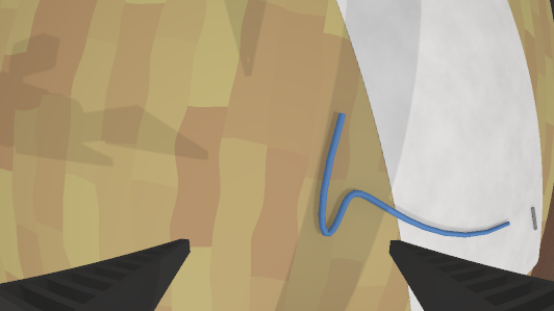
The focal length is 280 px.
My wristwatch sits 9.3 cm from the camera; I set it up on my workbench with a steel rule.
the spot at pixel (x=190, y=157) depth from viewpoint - 23.9 cm
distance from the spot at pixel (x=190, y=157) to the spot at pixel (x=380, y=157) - 18.4 cm
